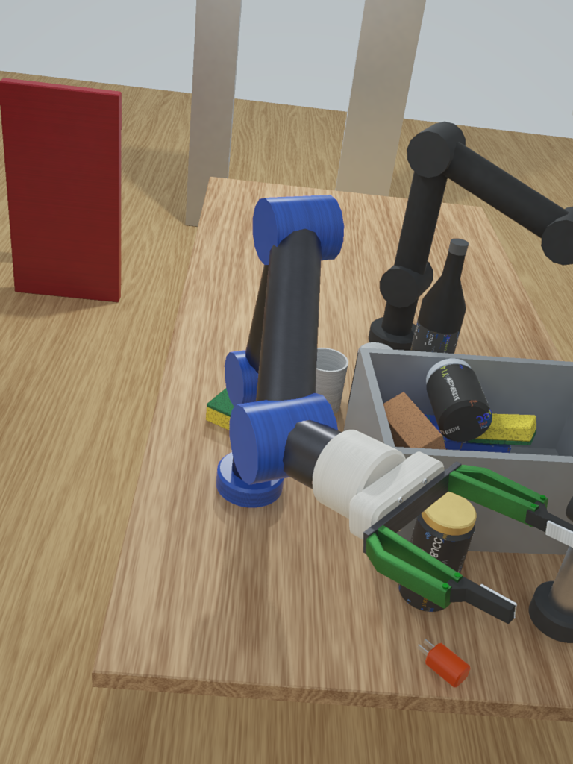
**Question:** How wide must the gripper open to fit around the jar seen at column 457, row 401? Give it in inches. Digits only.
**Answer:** 2.9

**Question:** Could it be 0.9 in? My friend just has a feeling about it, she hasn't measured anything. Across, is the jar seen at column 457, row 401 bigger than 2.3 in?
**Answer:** yes

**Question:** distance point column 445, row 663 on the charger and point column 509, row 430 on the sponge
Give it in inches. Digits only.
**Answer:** 14.7

